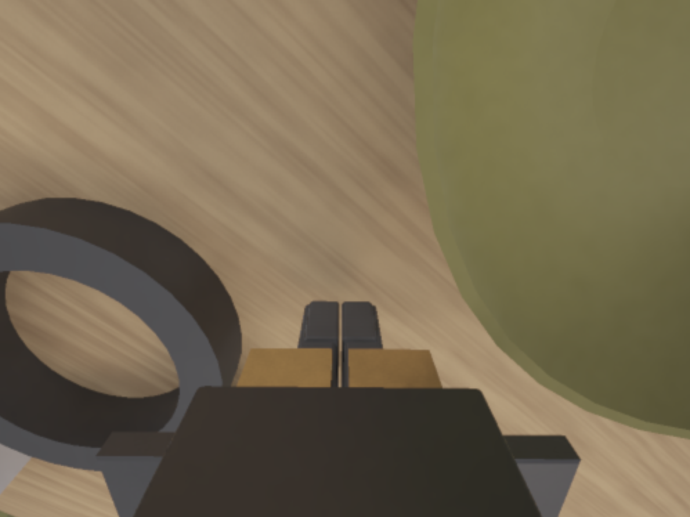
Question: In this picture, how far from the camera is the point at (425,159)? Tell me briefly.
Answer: Somewhere near 61 mm.

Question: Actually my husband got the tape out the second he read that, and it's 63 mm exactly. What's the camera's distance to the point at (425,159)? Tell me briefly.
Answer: 63 mm.

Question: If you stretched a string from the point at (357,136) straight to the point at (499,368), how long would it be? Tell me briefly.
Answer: It comes to 111 mm.

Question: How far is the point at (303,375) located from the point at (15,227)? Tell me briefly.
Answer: I get 90 mm.

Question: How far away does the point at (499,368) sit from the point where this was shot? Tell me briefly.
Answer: It's 149 mm away.

